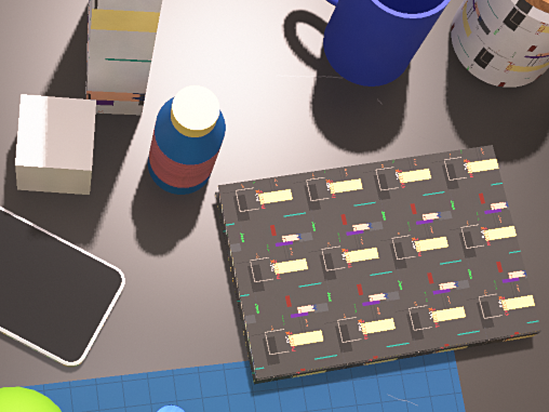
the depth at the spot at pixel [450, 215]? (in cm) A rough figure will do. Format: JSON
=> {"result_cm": 90}
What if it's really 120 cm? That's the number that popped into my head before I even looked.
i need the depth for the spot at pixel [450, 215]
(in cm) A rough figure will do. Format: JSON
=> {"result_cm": 90}
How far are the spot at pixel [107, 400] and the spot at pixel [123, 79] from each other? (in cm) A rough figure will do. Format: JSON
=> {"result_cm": 21}
